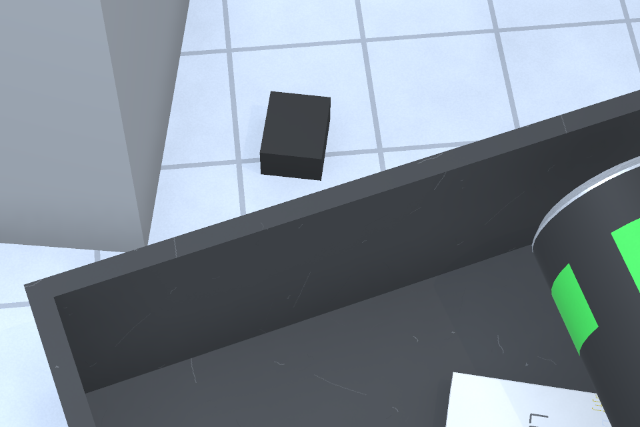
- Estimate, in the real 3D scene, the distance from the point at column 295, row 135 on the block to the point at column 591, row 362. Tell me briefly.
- Around 160 millimeters, point to point.
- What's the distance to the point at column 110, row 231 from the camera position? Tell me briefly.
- 546 millimeters or so.
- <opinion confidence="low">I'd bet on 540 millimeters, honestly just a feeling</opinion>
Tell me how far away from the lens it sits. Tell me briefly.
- I'd say 546 millimeters.
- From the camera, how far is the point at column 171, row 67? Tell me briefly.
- Its depth is about 589 millimeters.
